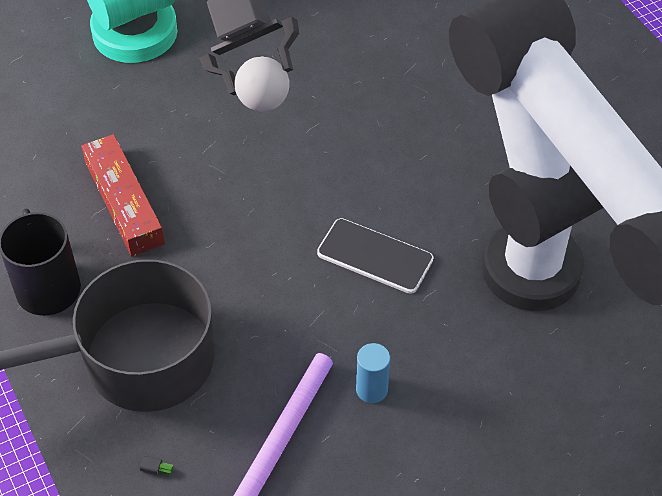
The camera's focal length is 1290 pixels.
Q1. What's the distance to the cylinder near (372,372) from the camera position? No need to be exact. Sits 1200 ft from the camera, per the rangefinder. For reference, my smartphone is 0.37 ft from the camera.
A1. That 1200 ft doesn't fit this picture. I'd estimate 5 ft.

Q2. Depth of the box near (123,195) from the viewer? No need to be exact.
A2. ~6 ft.

